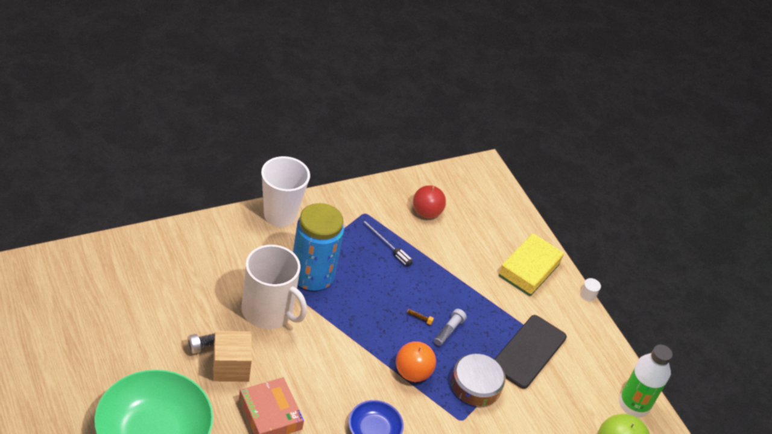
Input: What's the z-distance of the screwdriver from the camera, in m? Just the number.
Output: 2.03
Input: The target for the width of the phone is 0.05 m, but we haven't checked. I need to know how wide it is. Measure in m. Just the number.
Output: 0.07
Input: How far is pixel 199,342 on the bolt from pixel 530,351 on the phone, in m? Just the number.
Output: 0.55
